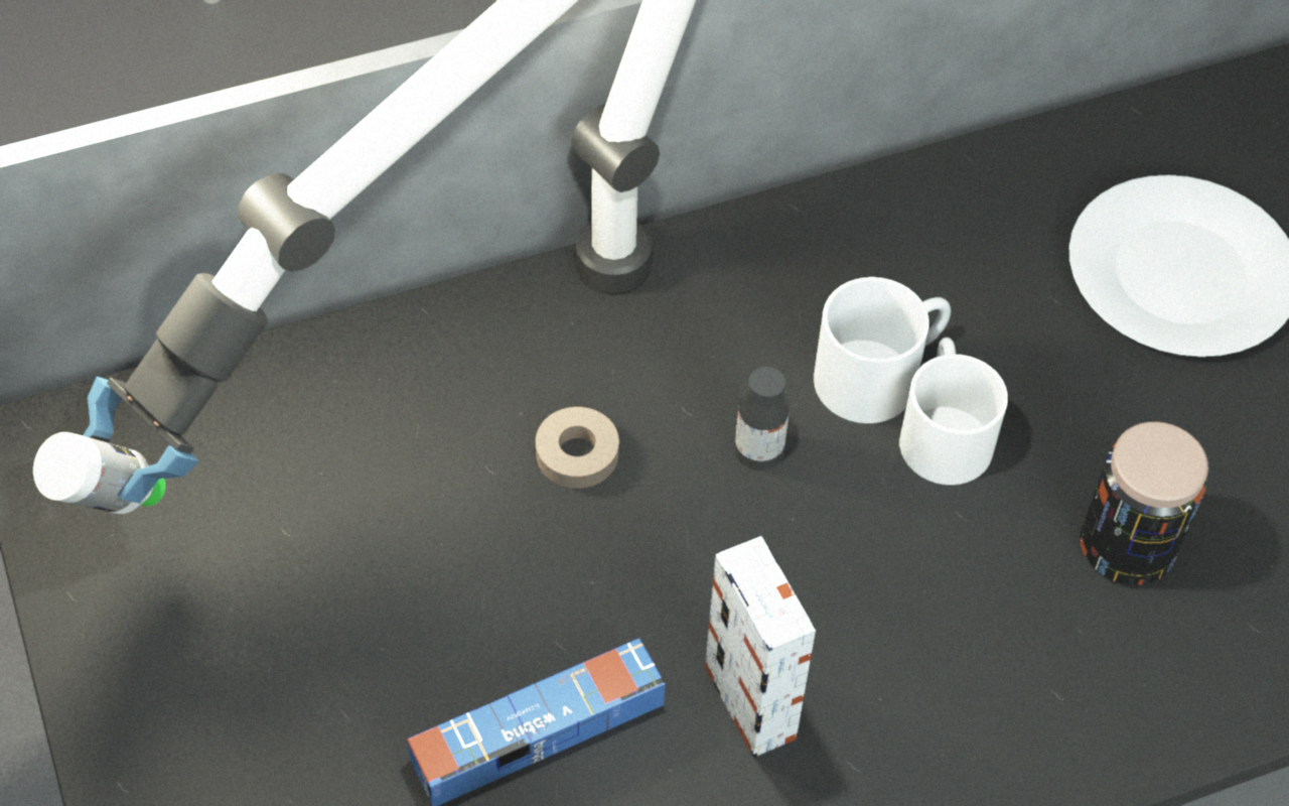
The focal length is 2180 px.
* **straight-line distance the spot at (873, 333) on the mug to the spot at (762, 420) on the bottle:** 18 cm
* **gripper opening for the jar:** 8 cm
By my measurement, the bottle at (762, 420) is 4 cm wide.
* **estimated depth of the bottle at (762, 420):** 180 cm
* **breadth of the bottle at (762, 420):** 4 cm
